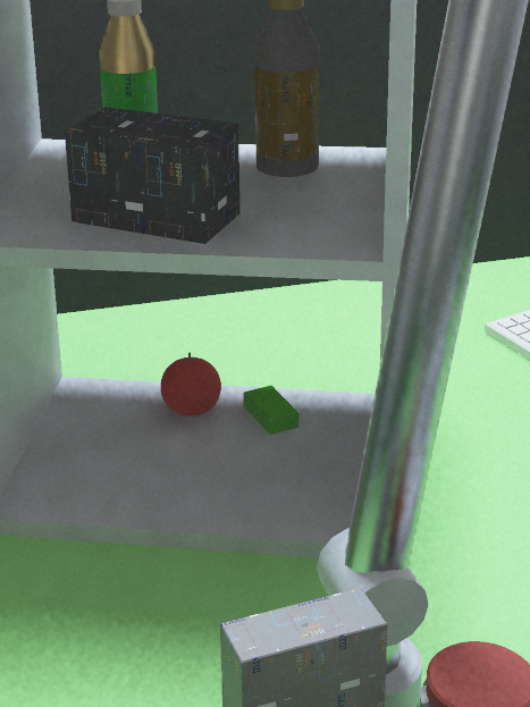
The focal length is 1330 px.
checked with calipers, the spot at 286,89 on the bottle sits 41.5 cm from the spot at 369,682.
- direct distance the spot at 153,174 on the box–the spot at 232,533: 25.5 cm.
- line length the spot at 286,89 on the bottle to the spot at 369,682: 41.5 cm.
